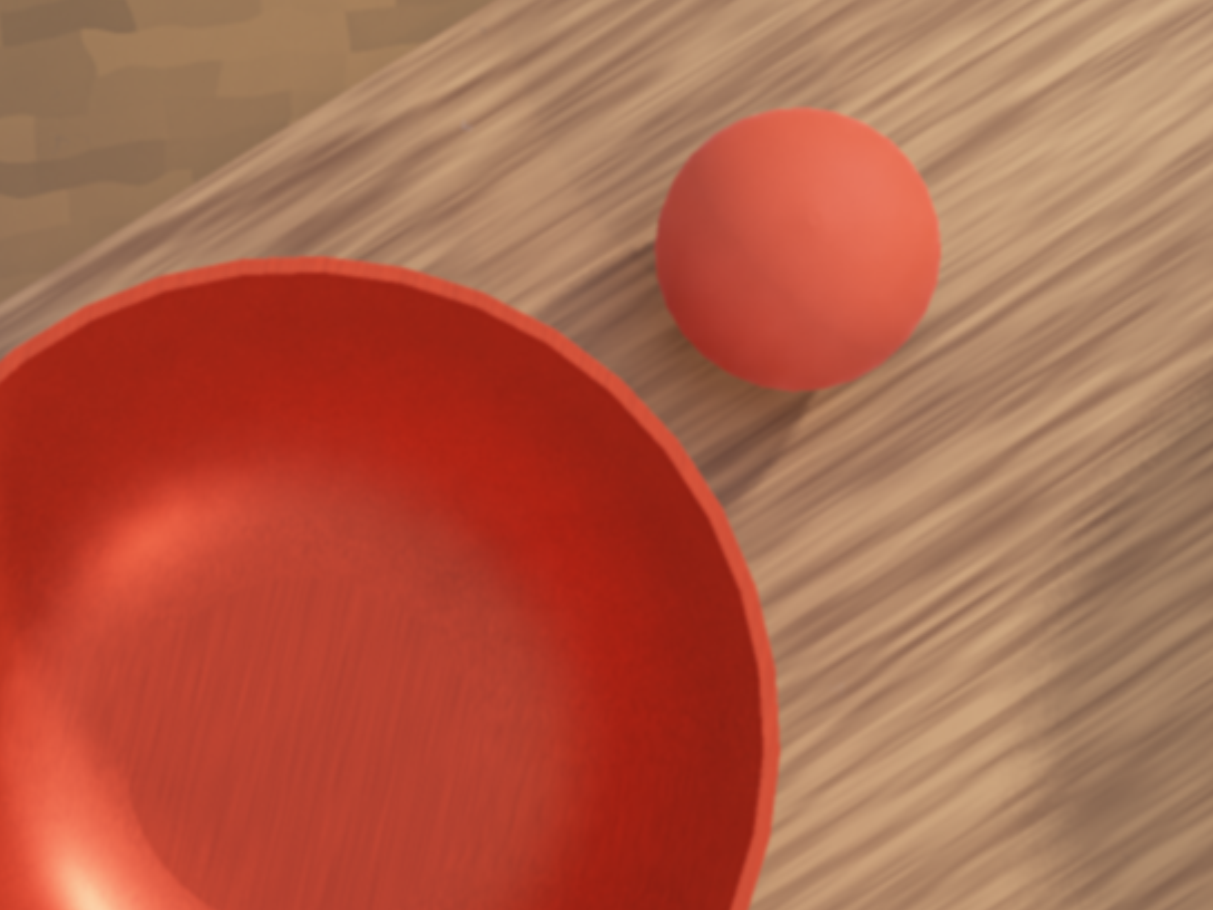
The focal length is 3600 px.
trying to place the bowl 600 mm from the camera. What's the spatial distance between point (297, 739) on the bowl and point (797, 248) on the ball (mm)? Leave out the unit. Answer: 142
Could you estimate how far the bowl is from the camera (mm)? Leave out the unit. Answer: 730
